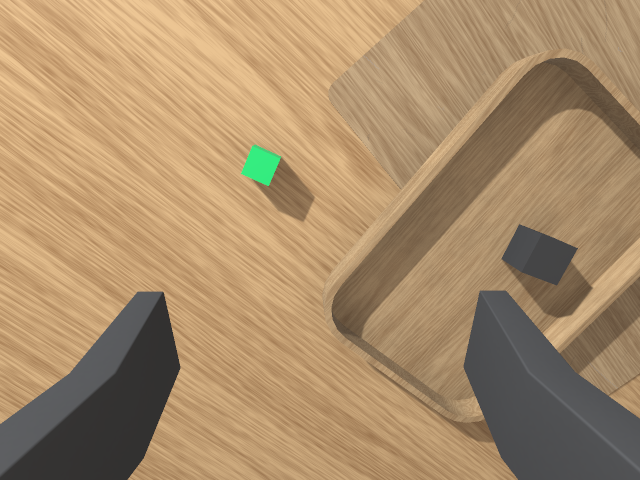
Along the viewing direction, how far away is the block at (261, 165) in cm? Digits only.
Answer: 31.5
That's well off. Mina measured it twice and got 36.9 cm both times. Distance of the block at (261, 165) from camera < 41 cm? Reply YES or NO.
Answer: YES.
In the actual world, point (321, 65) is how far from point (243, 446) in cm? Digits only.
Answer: 42.7
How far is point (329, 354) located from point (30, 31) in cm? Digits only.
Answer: 41.6
